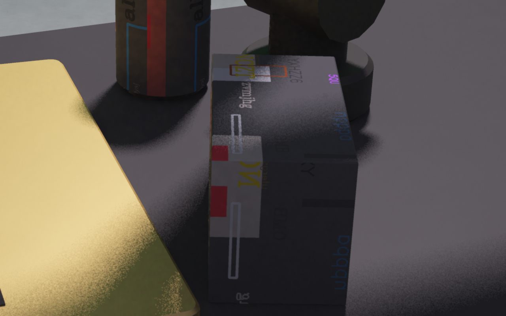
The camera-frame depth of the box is 598 millimetres.
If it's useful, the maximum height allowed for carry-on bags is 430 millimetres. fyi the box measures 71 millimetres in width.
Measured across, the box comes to 71 millimetres.
